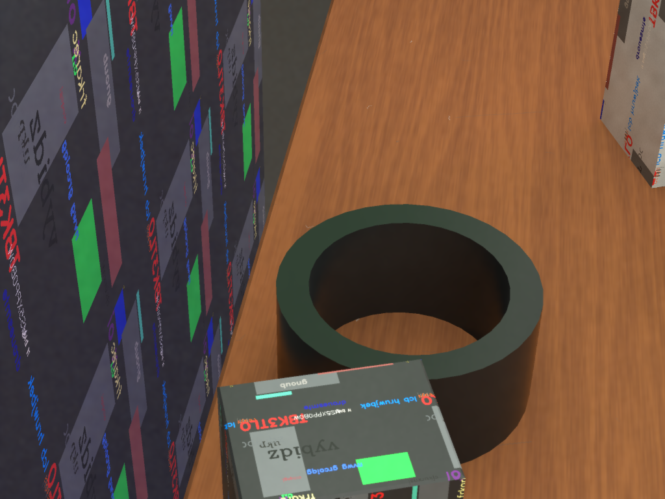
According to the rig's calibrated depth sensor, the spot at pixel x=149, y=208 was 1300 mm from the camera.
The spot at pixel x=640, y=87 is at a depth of 644 mm.
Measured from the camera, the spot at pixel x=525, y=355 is 501 mm away.
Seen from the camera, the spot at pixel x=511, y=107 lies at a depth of 704 mm.
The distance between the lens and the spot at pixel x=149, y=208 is 1300 mm.
